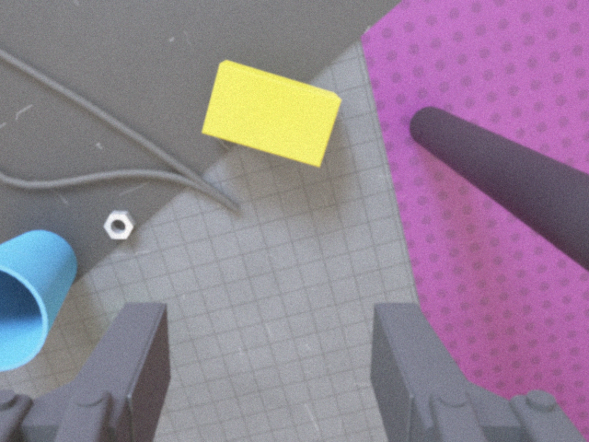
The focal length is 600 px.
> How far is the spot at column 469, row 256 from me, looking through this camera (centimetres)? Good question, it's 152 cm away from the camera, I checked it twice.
No need to estimate: it's 152 cm.
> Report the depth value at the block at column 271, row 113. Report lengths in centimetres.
41 cm from the camera.
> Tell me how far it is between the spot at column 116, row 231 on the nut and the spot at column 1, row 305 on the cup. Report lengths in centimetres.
I get 11 cm.
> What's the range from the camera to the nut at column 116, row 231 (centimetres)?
48 cm from the camera.
